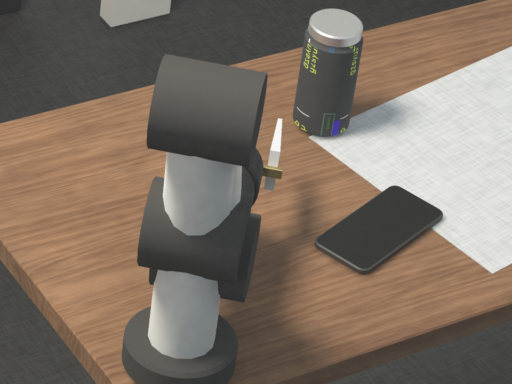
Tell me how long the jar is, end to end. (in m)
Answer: About 0.15 meters.
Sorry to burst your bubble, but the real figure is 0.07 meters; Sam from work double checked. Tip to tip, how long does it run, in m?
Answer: 0.07 meters.
